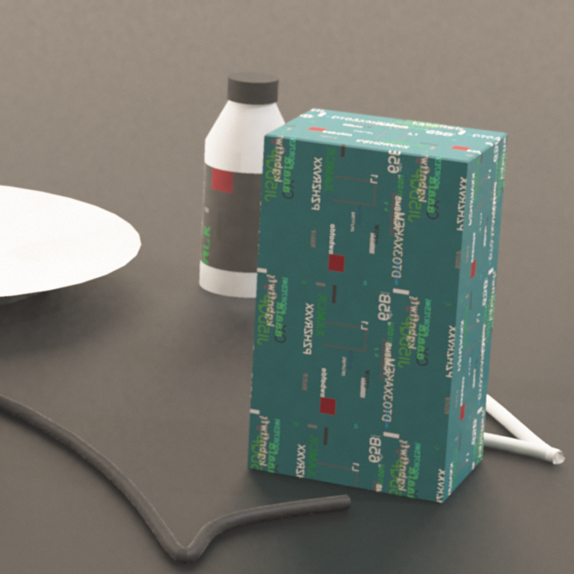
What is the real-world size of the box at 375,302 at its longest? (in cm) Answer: 17.5
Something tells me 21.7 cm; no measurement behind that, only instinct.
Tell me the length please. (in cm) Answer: 17.5
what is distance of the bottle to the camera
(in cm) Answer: 145.8
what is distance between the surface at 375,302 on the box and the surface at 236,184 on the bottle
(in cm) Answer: 31.7
